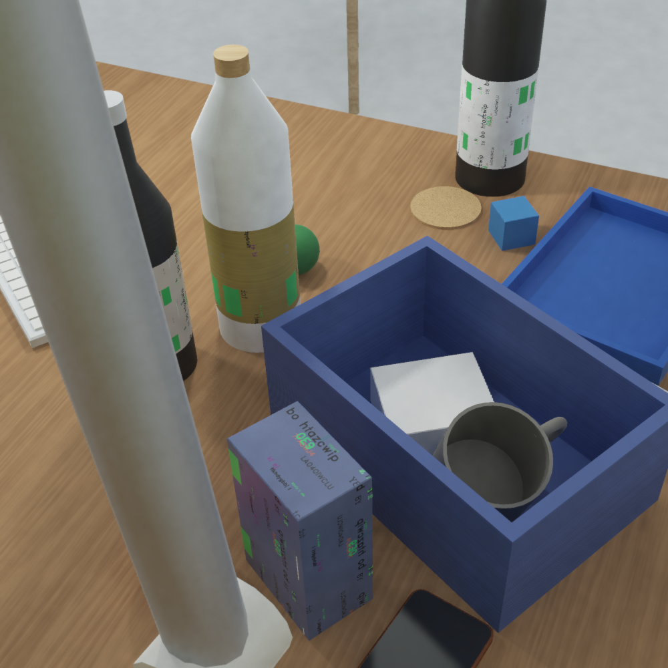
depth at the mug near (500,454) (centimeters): 83.9
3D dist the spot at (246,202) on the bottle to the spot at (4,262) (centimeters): 37.5
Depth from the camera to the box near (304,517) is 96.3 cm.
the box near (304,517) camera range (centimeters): 96.3
